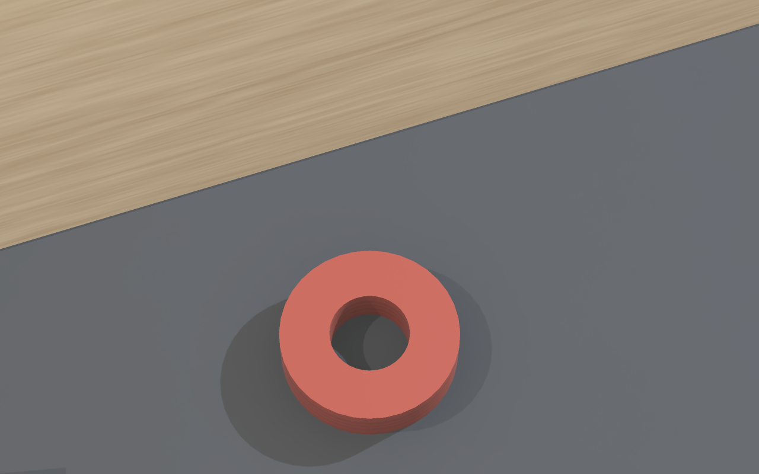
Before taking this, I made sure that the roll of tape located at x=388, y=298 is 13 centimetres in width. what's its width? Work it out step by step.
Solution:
Real size = 13.0 cm, as given
There's nothing to calculate: the width is 13.0 cm.
